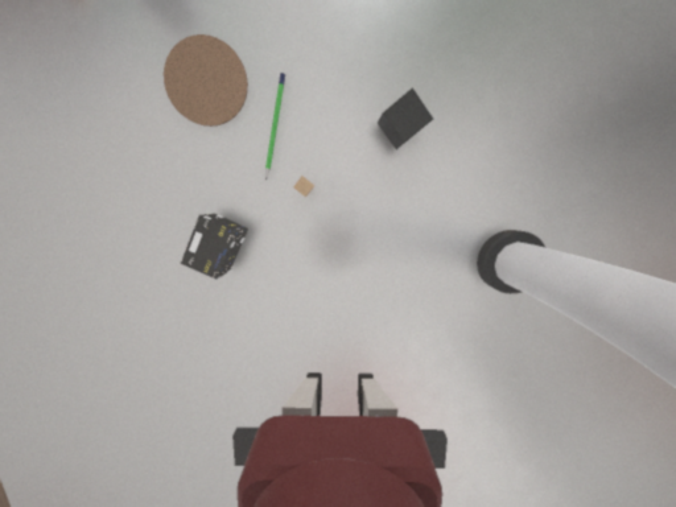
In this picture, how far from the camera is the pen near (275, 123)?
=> Estimated at 33.8 cm.
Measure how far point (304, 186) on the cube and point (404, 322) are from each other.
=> 24.5 cm or so.
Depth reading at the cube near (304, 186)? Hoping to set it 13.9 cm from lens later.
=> The cube near (304, 186) sits about 34.2 cm away.
